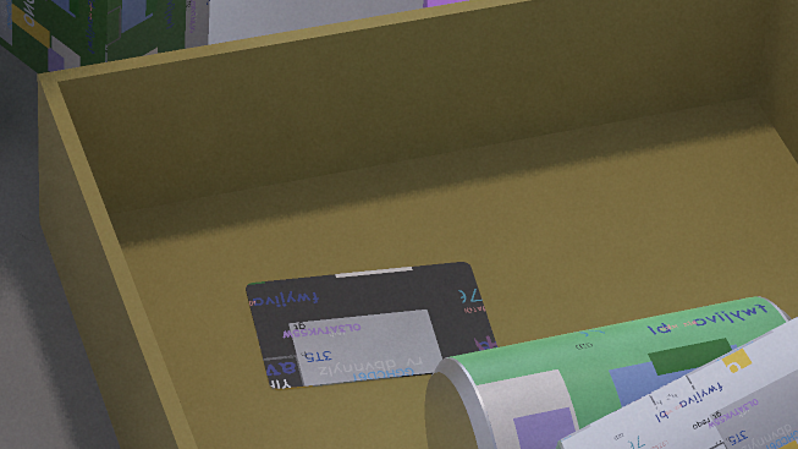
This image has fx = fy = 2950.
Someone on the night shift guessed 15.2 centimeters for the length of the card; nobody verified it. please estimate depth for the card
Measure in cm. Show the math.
Physical size ≈ 8.5 cm
Endpoints: (258, 337), (485, 313)
Apparent size = √((485 − 258)² + (337 − 313)²) = 228 px
Distance = focal length × physical size / apparent size = 2950 × 8.5 / 228 = 110.0 cm
